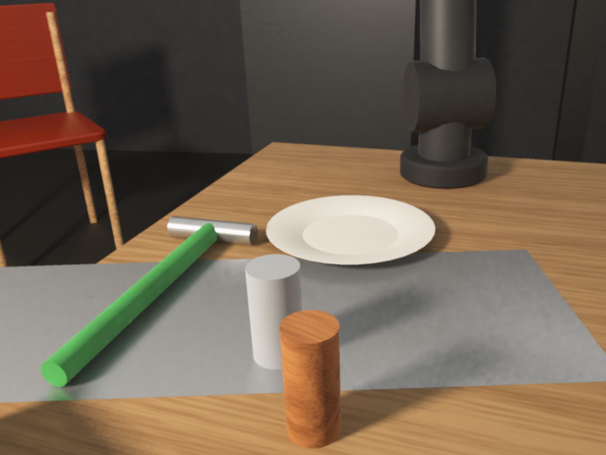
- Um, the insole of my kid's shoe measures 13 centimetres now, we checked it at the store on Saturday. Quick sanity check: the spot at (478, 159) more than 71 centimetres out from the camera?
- Yes
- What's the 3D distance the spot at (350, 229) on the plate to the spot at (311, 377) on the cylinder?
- 36.7 centimetres
